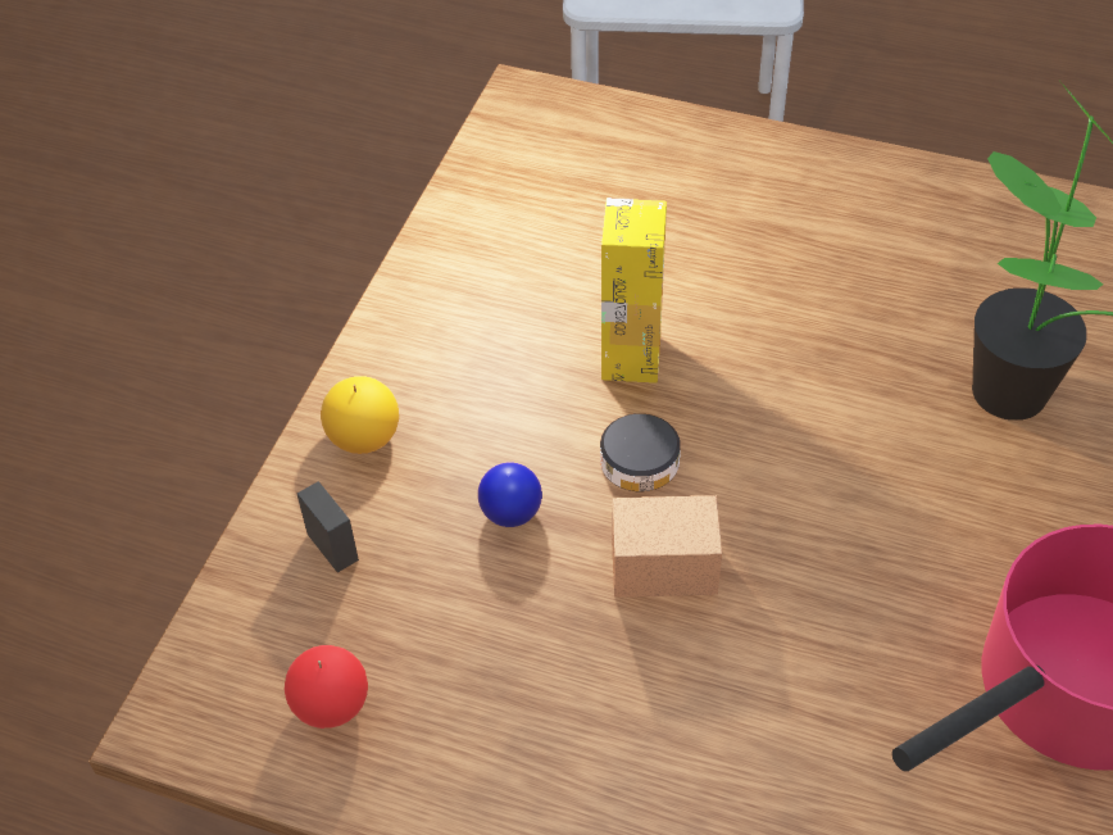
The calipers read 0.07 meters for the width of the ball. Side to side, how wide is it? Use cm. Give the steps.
Actual size ~ 7.0 cm (given)
So the width is 7.0 cm.
